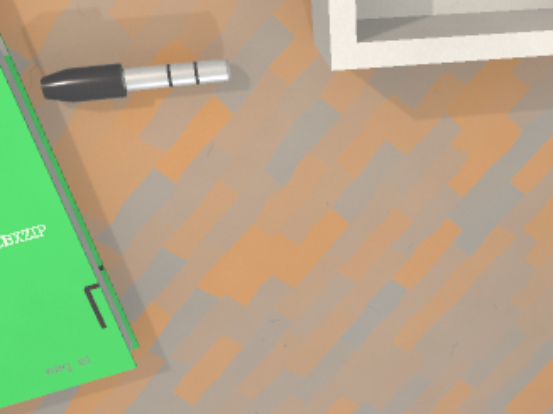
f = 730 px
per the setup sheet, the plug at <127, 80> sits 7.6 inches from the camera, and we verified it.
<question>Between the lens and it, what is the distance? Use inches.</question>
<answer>7.6</answer>
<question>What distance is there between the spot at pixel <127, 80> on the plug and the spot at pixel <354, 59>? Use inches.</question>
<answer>2.4</answer>
